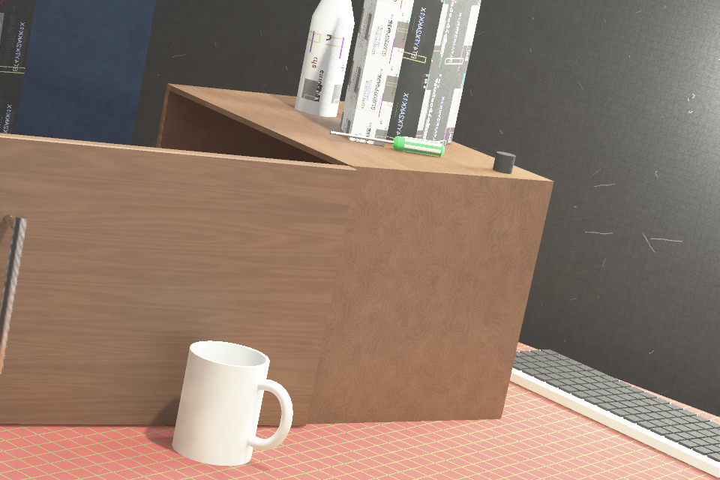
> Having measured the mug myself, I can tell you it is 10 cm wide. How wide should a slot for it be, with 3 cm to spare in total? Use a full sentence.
That would be 13 cm.
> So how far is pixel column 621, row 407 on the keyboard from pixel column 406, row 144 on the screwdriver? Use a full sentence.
Measured point to point, pixel column 621, row 407 on the keyboard and pixel column 406, row 144 on the screwdriver are 39 cm apart.
